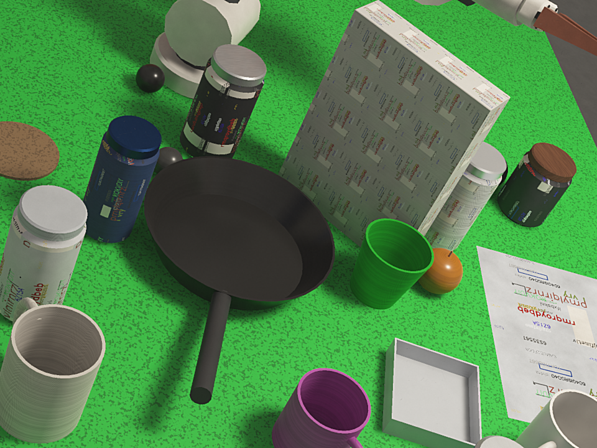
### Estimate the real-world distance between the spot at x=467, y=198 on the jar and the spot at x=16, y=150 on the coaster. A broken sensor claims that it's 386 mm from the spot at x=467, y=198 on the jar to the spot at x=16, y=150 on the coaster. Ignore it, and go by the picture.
Roughly 569 mm

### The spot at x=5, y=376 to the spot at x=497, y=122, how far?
Roughly 1019 mm

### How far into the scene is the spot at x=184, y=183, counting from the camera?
Roughly 1305 mm

